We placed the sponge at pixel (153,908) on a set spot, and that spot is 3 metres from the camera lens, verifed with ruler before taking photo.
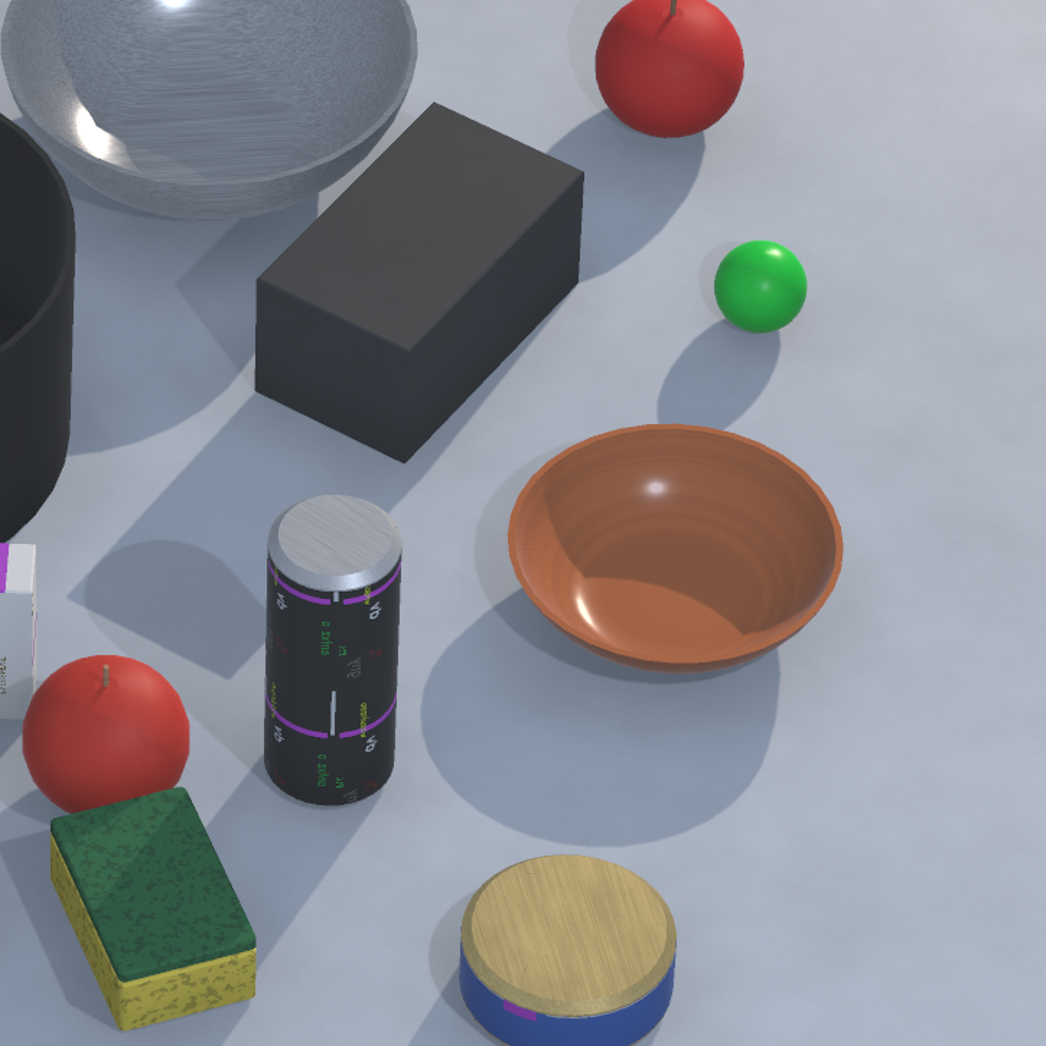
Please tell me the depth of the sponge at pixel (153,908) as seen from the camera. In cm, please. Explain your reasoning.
Distance from the camera ≈ 300.0 cm (given)
So the depth is 300.0 cm.
